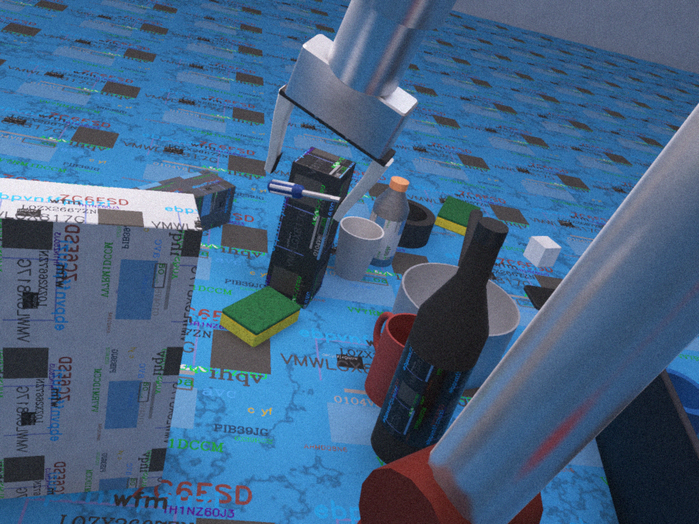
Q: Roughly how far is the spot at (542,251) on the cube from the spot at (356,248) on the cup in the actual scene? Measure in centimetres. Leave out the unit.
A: 43
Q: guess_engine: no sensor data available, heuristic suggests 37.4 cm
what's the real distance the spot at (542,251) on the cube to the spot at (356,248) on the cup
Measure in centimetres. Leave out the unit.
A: 43
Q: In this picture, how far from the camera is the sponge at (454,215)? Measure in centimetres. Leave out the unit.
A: 132.5
